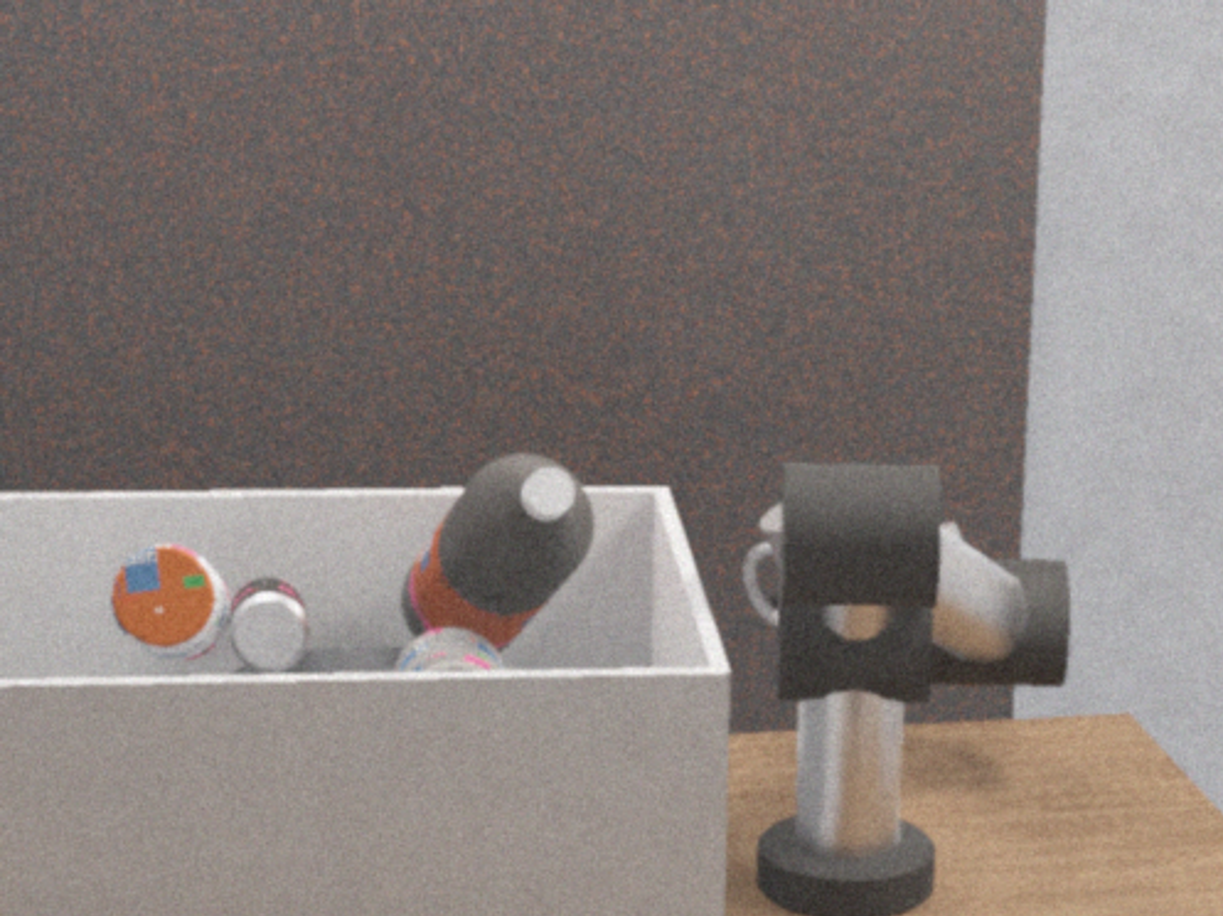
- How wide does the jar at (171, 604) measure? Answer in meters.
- 0.08 meters.
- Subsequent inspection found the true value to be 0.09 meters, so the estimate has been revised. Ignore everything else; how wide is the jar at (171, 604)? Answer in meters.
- 0.09 meters.
